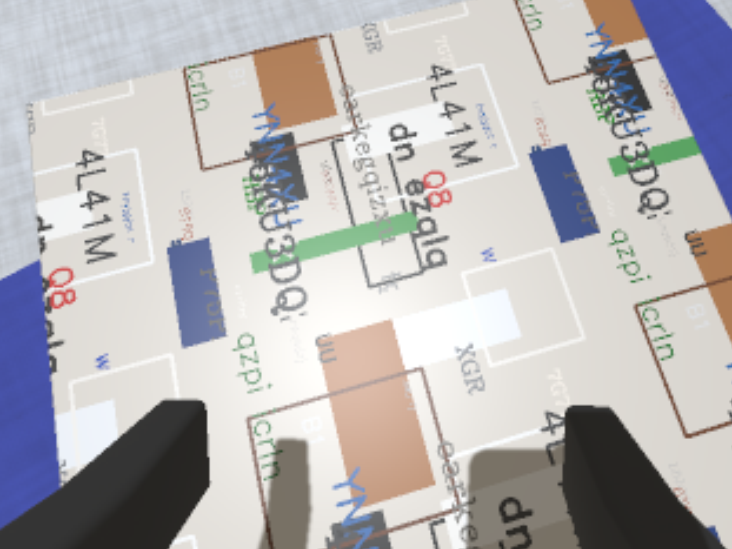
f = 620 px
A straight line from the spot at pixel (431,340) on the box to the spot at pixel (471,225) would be 37 mm long.
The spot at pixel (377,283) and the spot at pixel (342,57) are 78 mm apart.
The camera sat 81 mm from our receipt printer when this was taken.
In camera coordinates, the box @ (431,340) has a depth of 181 mm.
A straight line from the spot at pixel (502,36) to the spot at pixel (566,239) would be 74 mm long.
